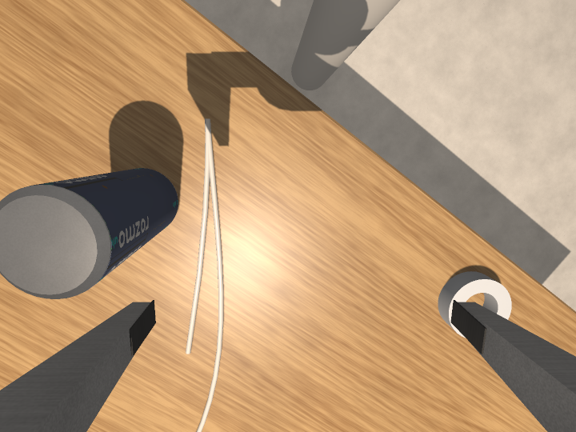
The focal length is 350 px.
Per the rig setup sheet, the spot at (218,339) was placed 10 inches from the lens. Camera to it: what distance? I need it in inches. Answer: 10 inches
